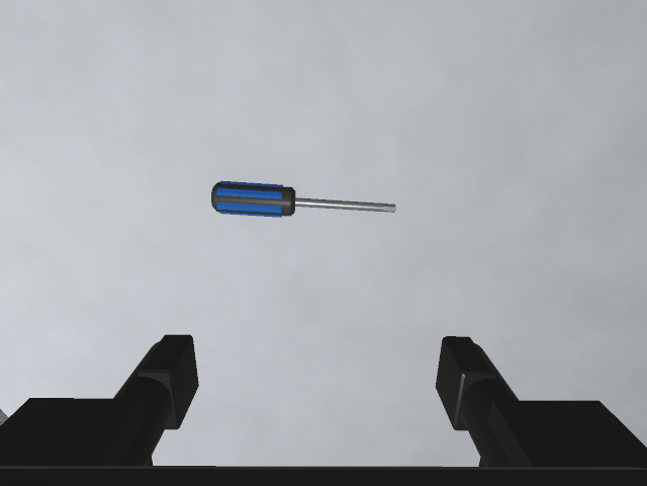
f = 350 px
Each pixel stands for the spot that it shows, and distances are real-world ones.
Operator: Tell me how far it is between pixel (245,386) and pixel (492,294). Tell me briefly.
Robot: It comes to 10 in.
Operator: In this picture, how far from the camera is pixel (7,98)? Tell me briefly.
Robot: About 10 in.
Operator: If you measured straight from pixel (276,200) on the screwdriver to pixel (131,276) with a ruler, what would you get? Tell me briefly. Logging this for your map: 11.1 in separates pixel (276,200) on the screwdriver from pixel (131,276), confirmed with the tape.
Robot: 11.1 in
